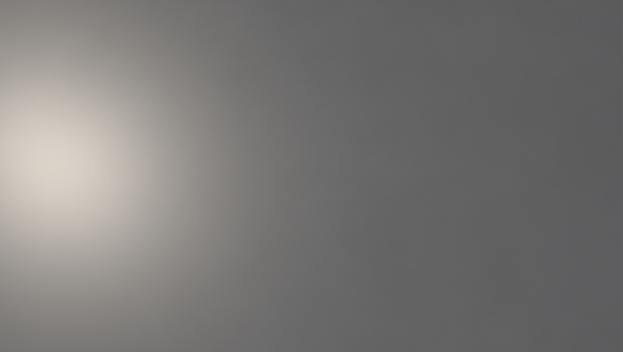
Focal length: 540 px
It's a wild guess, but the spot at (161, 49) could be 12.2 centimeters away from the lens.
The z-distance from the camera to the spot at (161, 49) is 32.6 centimeters.
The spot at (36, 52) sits 33.6 centimeters from the camera.
